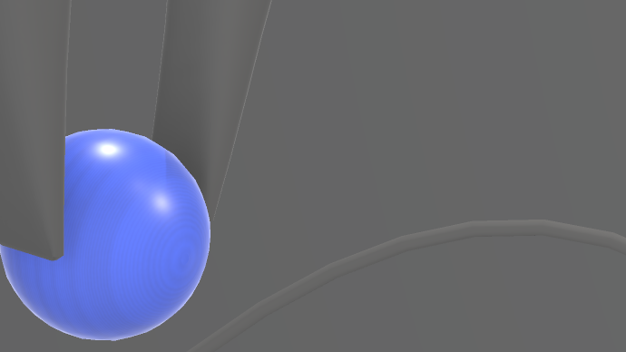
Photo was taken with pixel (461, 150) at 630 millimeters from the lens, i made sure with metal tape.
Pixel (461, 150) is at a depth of 630 millimeters.
